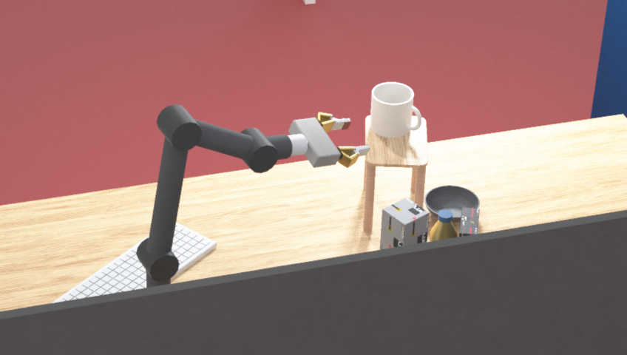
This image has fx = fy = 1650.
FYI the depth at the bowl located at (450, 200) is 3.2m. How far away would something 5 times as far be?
16m
